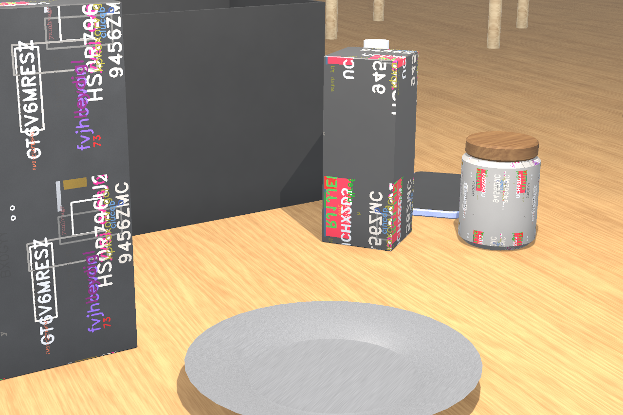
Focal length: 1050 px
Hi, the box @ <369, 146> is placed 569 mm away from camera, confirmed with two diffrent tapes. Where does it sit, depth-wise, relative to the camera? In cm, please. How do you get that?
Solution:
Depth = 56.9 cm (as stated)
So the depth is 56.9 cm.
